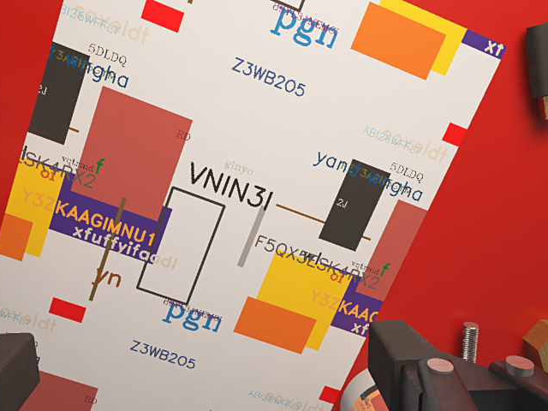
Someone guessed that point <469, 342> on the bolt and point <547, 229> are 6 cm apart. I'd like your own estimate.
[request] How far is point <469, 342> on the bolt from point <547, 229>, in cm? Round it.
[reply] 8
